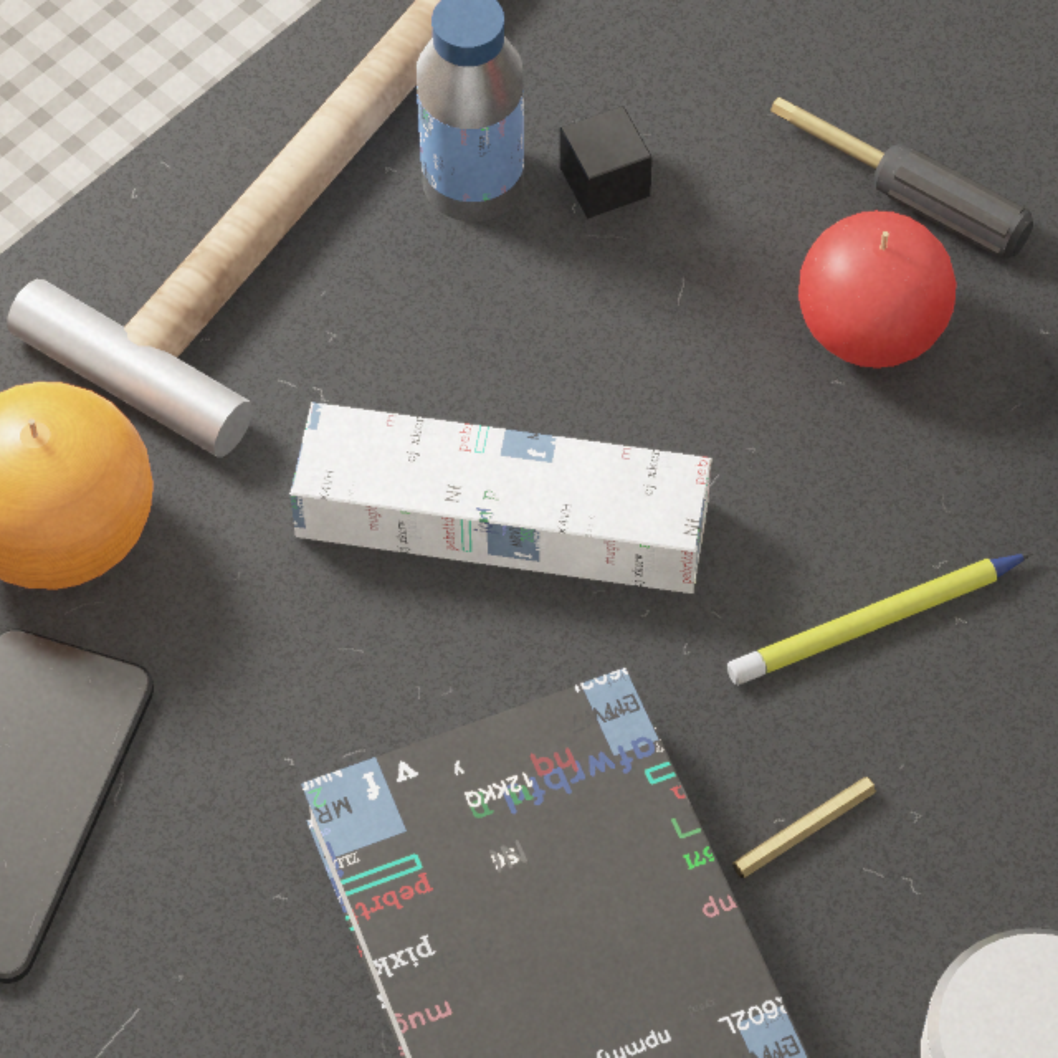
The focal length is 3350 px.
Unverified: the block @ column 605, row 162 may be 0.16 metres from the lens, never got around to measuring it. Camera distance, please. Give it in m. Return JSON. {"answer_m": 1.45}
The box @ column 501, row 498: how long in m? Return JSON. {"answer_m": 0.17}
